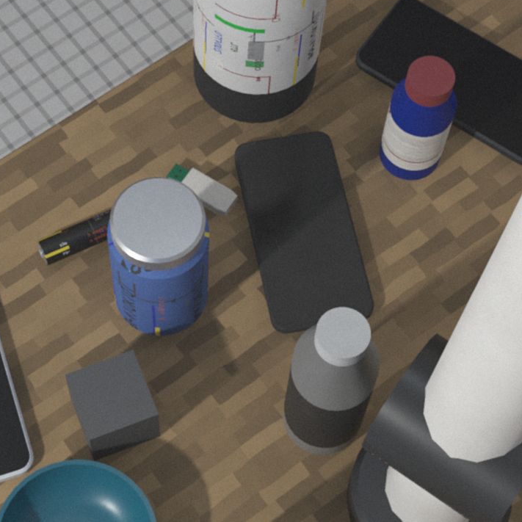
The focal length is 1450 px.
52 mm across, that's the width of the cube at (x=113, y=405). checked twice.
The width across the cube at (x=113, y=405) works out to 52 mm.
